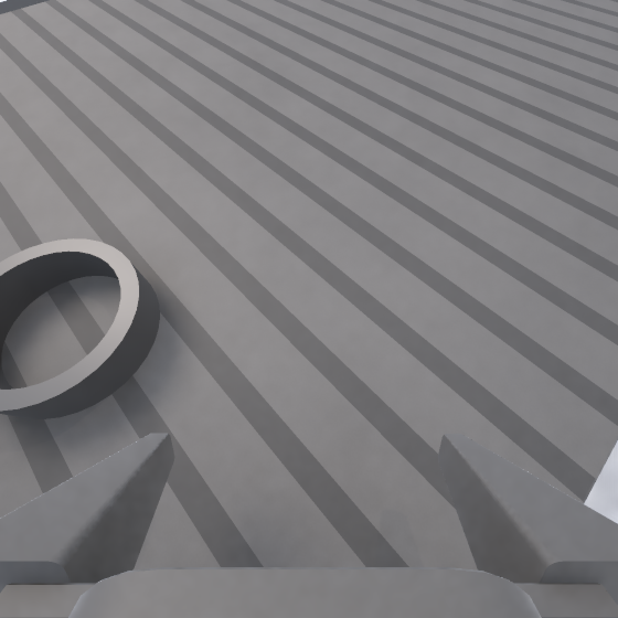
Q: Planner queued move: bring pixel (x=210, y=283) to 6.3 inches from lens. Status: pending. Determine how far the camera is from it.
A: 7.3 inches.
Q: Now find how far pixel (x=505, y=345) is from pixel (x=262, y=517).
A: 5.9 inches.
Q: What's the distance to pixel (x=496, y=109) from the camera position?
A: 10.5 inches.
